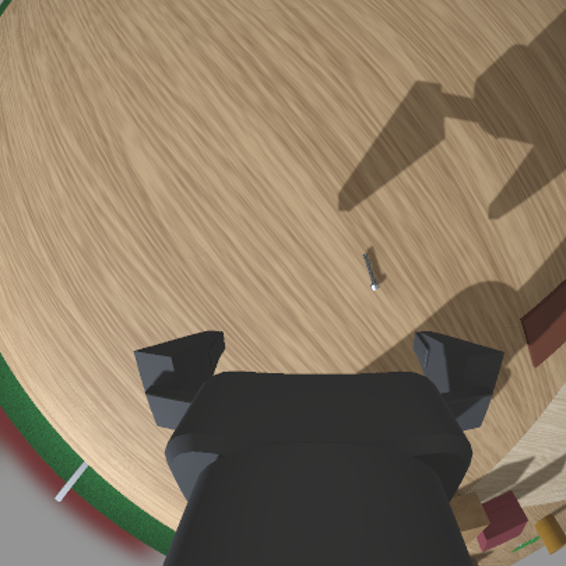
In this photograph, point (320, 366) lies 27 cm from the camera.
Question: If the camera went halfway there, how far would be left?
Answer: 13.5 cm

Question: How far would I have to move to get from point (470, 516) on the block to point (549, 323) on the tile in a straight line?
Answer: 32.2 cm

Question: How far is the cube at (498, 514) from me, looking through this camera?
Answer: 28.3 cm

